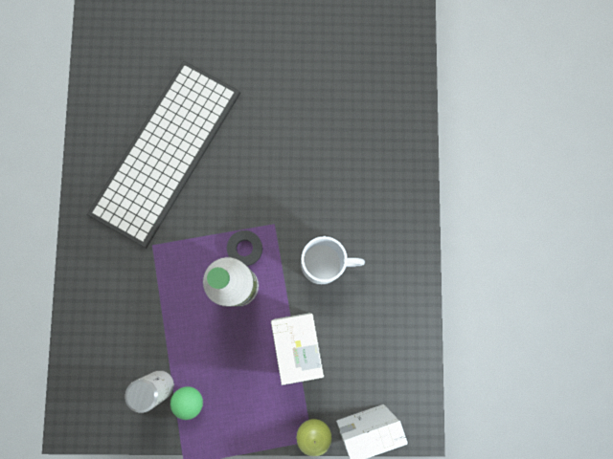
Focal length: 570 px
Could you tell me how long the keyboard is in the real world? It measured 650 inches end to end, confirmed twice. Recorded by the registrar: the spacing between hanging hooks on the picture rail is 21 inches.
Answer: About 14 inches, going by the photo. Is 650 inches a typo?
